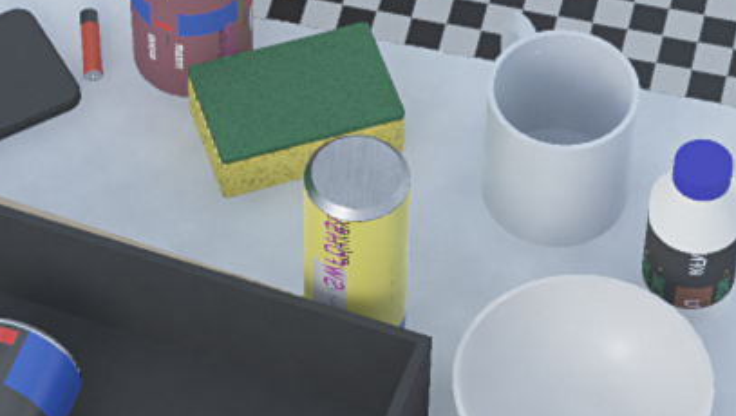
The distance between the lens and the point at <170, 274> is 1.99 meters.
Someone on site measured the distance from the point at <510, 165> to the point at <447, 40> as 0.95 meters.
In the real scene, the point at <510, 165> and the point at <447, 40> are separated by 0.95 meters, point to point.
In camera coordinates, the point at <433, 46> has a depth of 2.99 meters.
